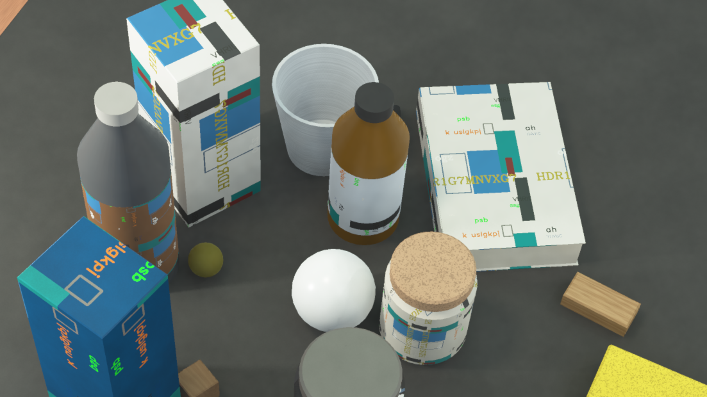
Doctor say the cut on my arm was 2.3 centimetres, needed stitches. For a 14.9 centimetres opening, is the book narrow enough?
yes
